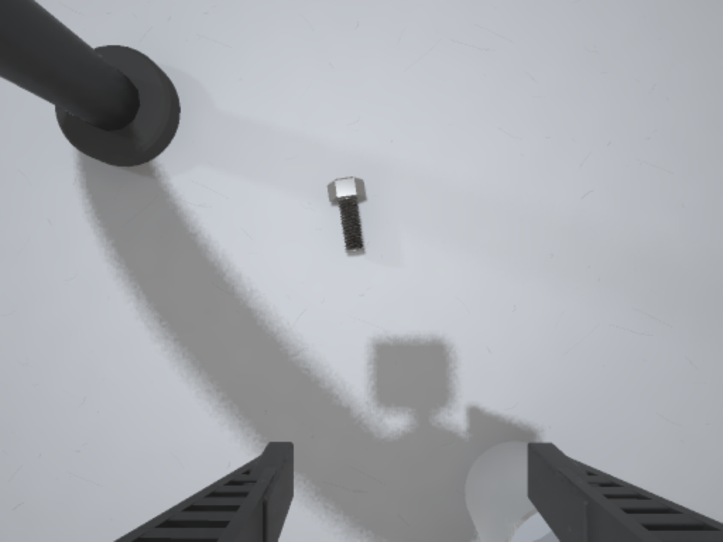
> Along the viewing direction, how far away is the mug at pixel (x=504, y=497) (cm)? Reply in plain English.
It's about 27.1 centimetres away.
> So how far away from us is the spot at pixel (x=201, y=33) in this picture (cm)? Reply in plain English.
The spot at pixel (x=201, y=33) sits about 33.8 centimetres away.
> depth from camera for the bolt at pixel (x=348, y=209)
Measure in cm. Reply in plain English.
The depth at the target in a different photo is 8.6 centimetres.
It's about 31.7 centimetres away.
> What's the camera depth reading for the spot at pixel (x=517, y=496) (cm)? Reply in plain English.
Depth: 26.4 centimetres.
